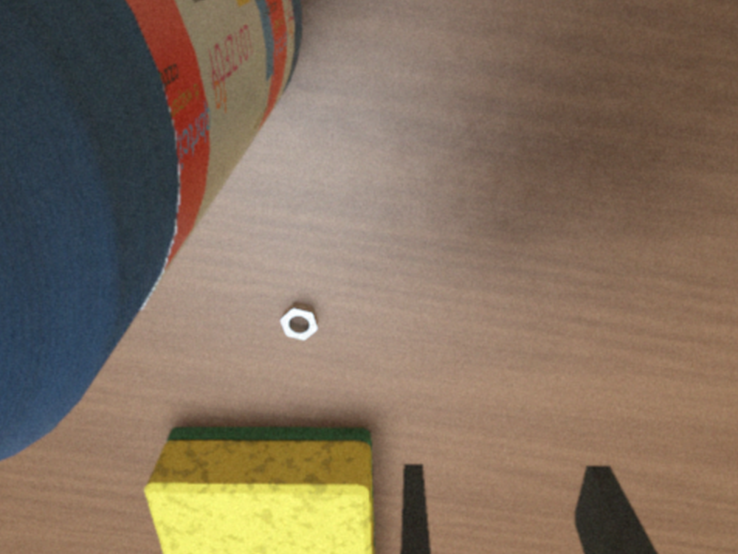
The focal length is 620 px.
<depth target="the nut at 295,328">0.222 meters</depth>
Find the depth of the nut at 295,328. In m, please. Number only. 0.222
